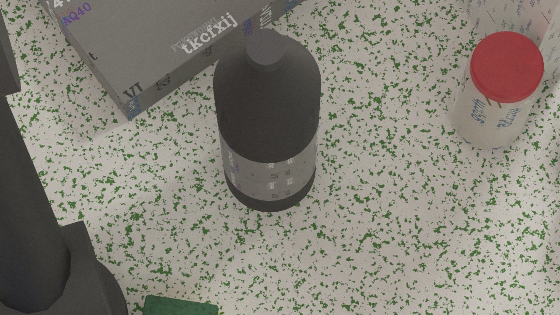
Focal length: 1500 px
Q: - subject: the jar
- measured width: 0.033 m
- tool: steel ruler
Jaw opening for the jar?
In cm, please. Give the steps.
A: Real size = 3.3 cm (from the question)
Answer: 3.3 cm
